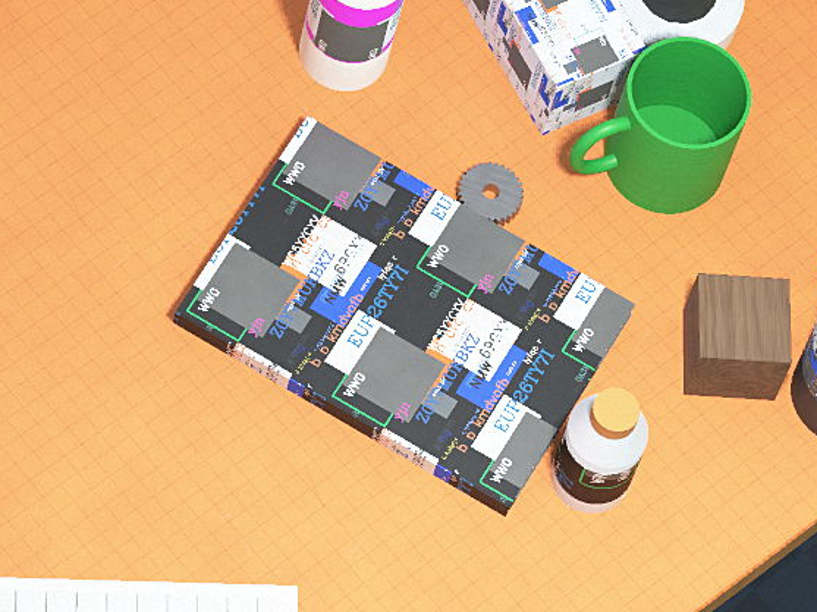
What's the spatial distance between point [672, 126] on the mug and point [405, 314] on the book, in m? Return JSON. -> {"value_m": 0.24}
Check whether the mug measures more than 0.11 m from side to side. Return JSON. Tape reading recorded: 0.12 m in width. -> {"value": true}
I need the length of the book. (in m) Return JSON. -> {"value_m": 0.25}
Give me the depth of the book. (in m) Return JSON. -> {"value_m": 3.5}
